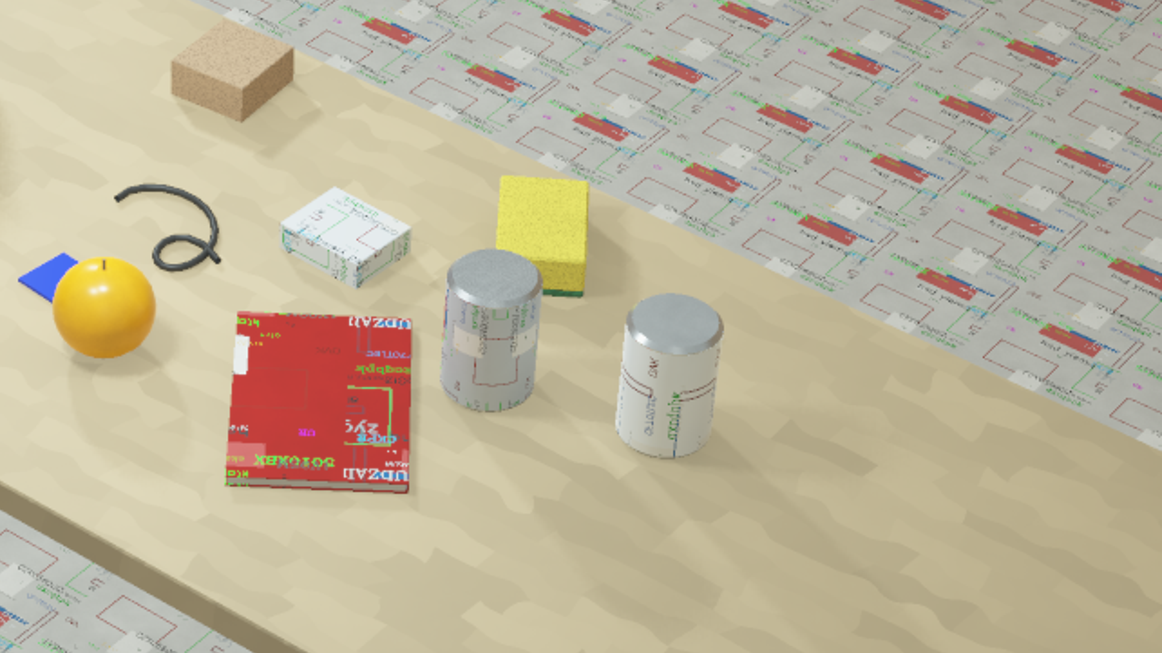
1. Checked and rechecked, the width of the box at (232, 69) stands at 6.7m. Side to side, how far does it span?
I think there's been a mix-up: it looks like 0.09m, not 6.7m.
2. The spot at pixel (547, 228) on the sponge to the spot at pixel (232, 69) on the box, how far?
It comes to 0.34m.
